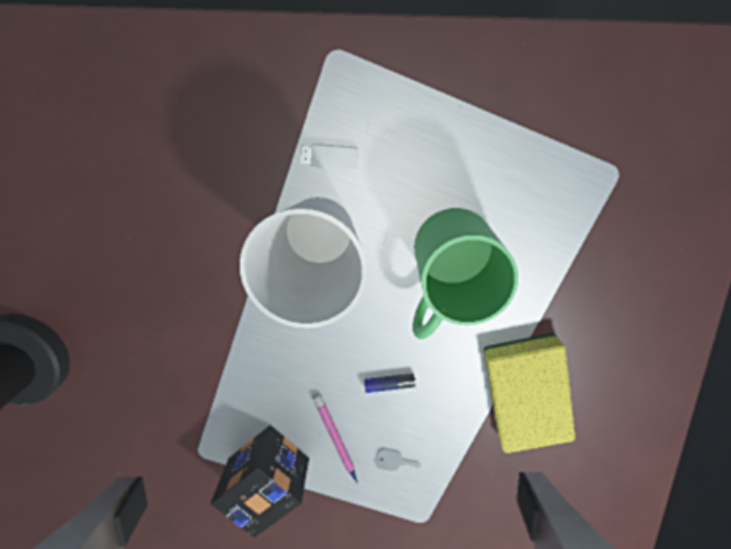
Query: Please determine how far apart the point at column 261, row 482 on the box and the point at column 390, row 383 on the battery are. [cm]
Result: approximately 14.9 cm
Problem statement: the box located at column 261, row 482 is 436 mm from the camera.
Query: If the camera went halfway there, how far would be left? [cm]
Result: 21.8 cm
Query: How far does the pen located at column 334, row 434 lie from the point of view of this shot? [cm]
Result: approximately 47.8 cm
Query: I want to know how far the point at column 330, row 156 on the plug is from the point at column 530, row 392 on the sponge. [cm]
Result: approximately 26.3 cm
